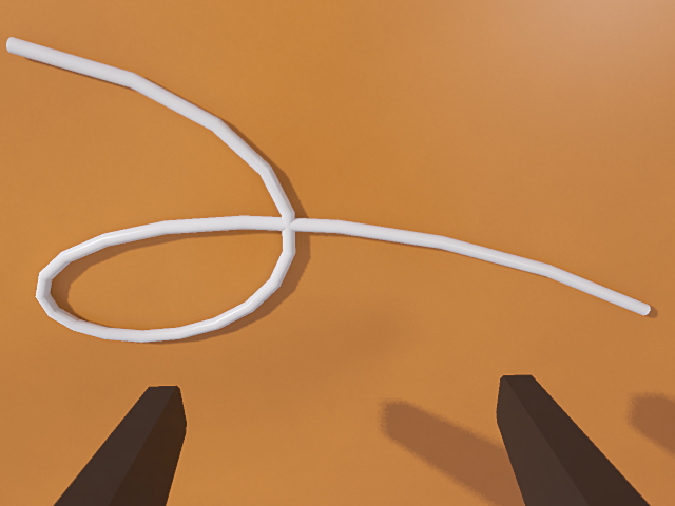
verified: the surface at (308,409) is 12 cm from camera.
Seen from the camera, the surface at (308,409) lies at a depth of 12 cm.
